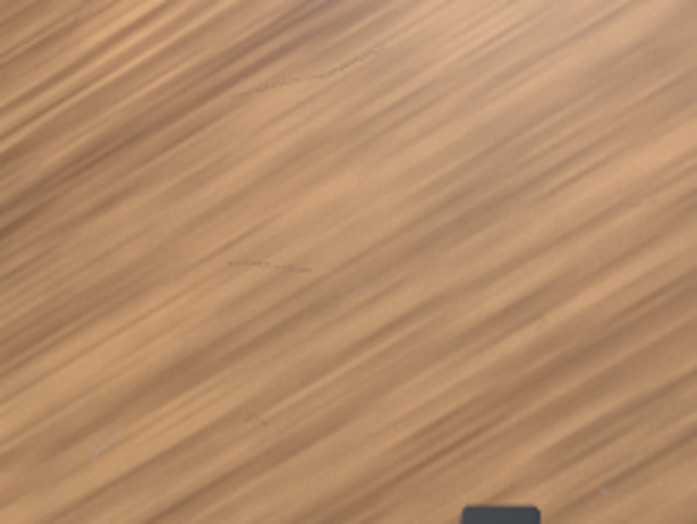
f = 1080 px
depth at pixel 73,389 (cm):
28
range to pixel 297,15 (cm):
29
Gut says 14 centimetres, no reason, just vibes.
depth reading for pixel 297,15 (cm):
29
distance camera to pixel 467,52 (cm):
26
